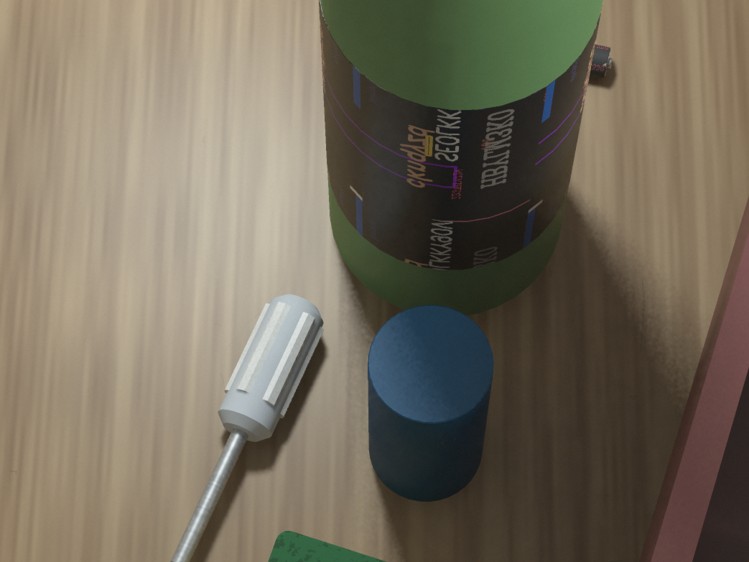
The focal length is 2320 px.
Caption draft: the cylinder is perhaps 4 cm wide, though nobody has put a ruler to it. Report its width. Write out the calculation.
Depth ~ 65.9 cm
Edges: (368, 403), (488, 403)
Size in pixels = 488 - 368 = 120 px
Physical size = depth * size in pixels / focal length = 65.9 * 120 / 2320 = 3.4 cm
